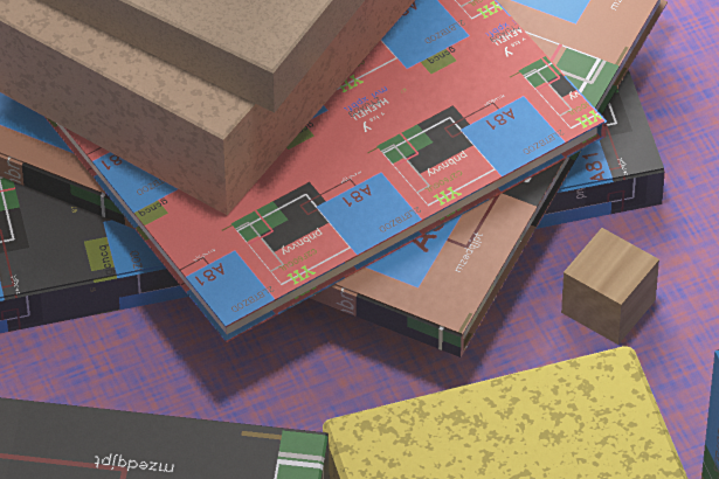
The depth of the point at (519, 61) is 1.43 metres.
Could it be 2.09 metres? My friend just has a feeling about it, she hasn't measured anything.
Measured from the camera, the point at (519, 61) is 1.43 metres away.
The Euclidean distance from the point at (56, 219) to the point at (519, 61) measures 0.16 metres.
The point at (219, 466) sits 1.29 metres from the camera.
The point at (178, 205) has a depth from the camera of 1.39 metres.
